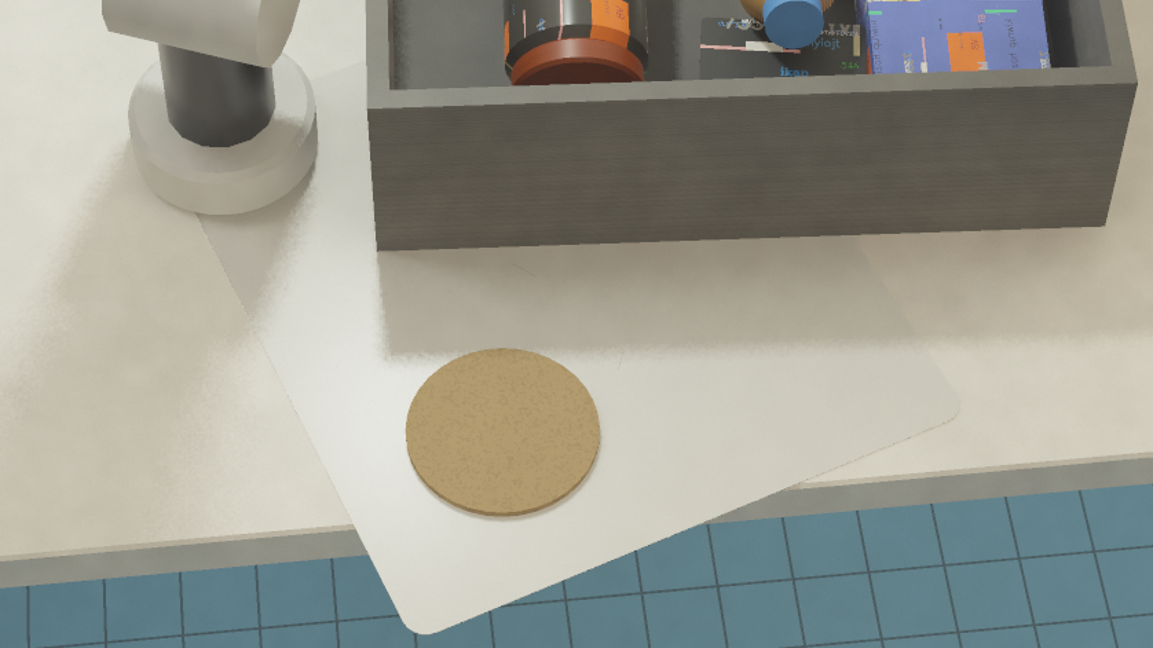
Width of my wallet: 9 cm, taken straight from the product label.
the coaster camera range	164 cm
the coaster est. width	10 cm
